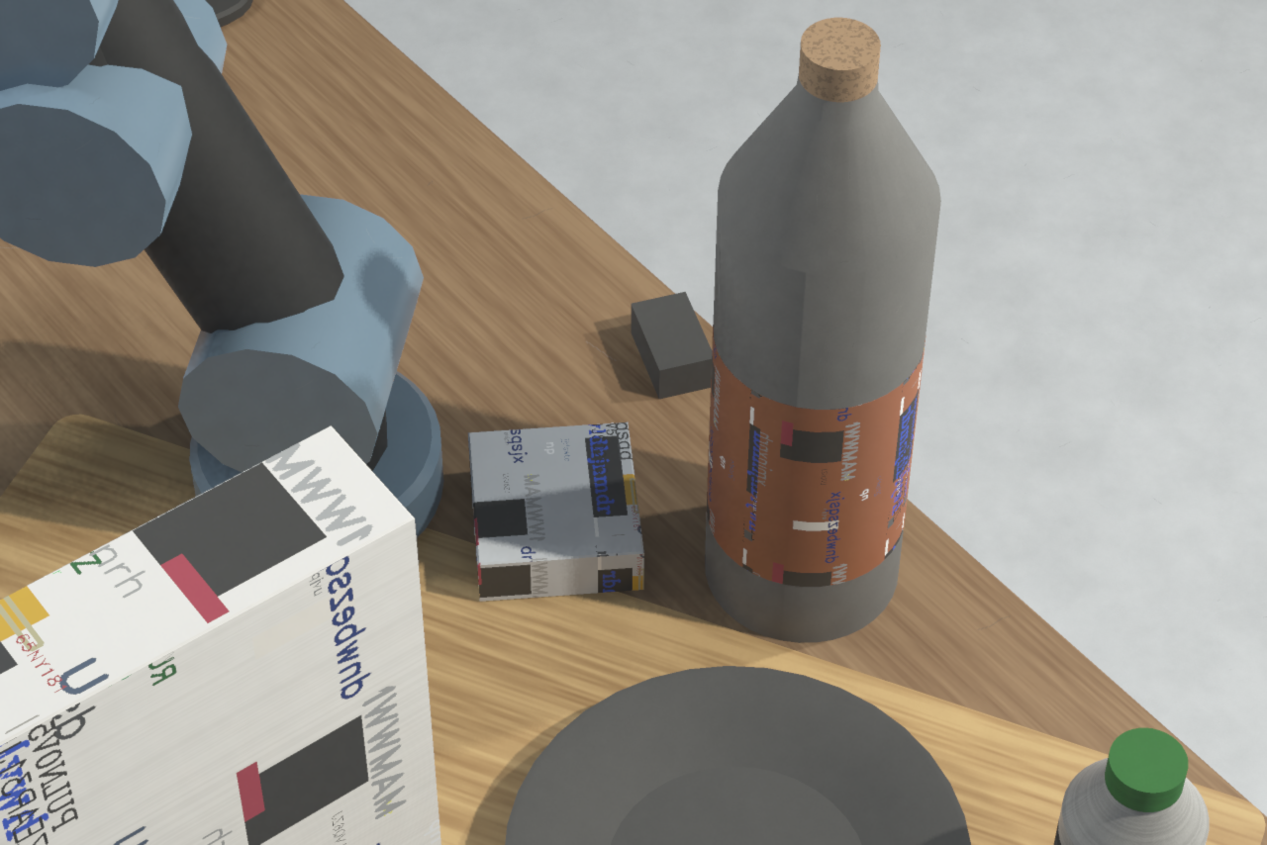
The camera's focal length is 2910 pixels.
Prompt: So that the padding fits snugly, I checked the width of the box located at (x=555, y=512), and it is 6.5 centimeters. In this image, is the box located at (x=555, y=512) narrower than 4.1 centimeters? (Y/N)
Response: N.

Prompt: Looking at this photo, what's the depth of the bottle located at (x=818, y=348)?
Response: Approx. 100.8 centimeters.

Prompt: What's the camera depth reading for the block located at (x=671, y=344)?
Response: Approx. 121.3 centimeters.

